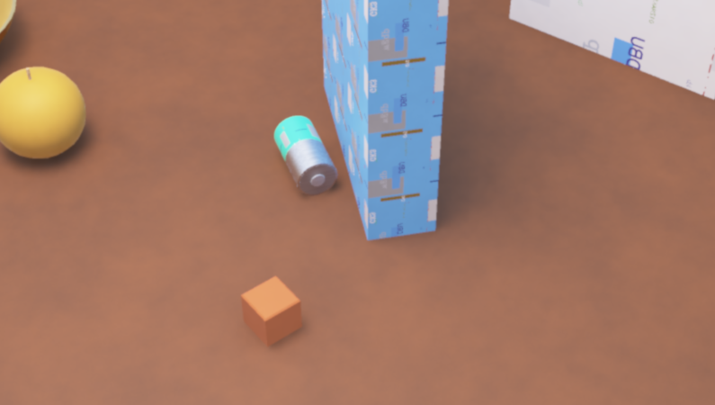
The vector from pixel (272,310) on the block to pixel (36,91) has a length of 27.5 cm.
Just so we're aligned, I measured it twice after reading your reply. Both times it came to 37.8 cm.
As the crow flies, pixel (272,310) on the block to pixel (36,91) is 37.8 cm.
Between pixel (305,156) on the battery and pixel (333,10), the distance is 15.7 cm.
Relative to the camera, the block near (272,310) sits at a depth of 112.1 cm.
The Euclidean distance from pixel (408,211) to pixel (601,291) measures 20.9 cm.
